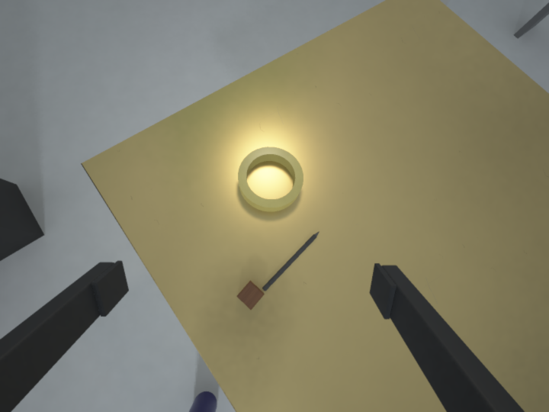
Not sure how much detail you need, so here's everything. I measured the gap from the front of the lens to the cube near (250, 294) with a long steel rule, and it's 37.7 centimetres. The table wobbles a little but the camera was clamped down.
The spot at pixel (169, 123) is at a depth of 48.6 centimetres.
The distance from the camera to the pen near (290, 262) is 41.9 centimetres.
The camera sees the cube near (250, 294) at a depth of 37.7 centimetres.
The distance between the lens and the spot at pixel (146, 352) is 111.2 centimetres.
